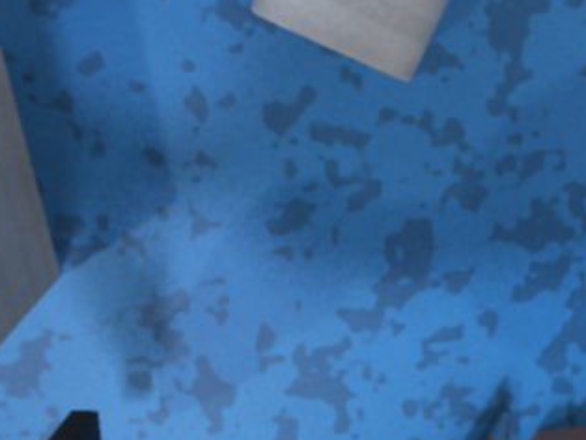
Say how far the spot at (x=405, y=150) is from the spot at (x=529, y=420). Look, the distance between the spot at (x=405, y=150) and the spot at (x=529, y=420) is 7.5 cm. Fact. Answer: 7.5 cm.
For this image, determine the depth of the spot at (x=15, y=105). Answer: About 15.9 cm.
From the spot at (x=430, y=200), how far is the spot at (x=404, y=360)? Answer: About 4 cm.
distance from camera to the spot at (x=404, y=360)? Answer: About 17.5 cm.
